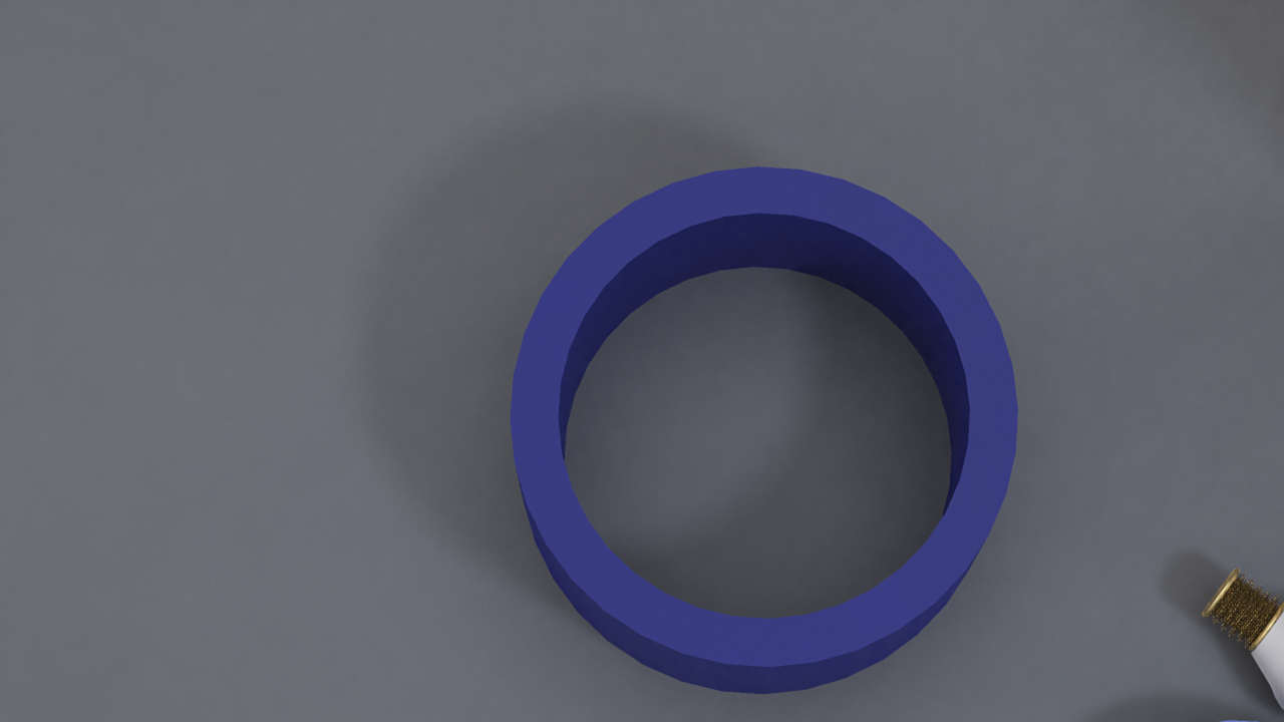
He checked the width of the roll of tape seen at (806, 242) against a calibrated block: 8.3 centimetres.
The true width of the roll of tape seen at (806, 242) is 8.3 centimetres.
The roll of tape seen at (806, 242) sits 67.2 centimetres from the camera.
